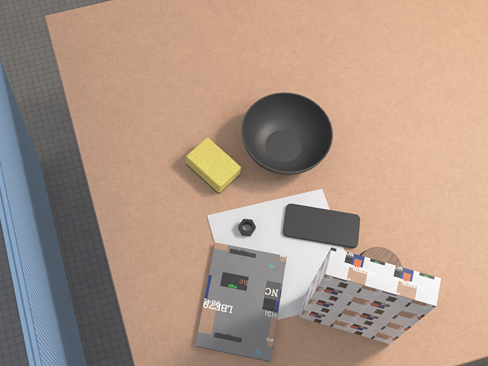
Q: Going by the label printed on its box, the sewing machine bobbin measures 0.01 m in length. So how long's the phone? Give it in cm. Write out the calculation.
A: Distance ≈ 156.6 cm
Endpoints: (284, 219), (359, 232)
Span in pixels = √((359 − 284)² + (232 − 219)²) = 76 px
Focal length ≈ 740 px
Real span = distance × span in pixels ÷ focal length = 156.6 × 76 ÷ 740 = 16.1 cm
